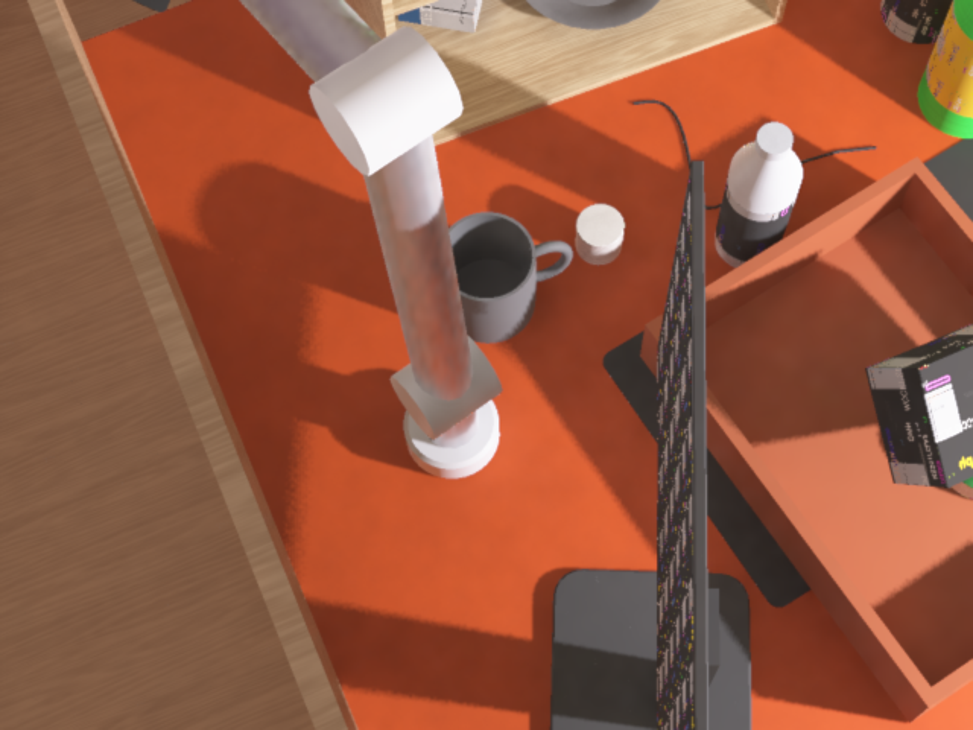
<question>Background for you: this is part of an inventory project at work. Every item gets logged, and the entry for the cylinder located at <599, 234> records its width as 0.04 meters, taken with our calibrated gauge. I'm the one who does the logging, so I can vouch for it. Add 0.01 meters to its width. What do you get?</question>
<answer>0.05 meters</answer>
